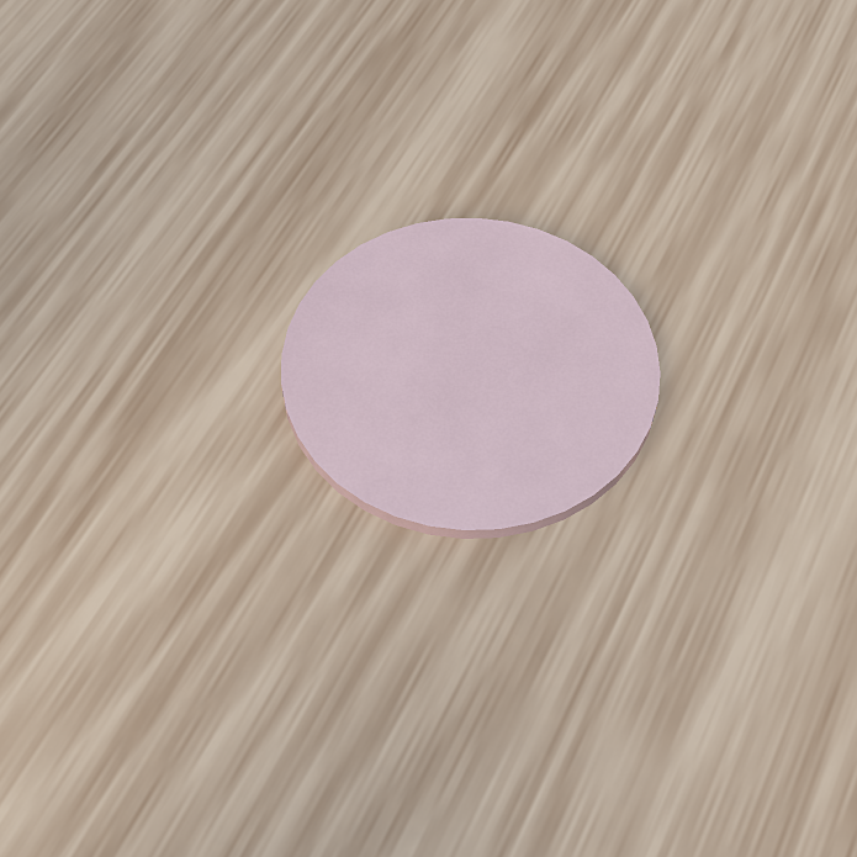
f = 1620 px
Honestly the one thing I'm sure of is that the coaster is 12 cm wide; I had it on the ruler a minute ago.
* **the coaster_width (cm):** 12
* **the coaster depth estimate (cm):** 51.6
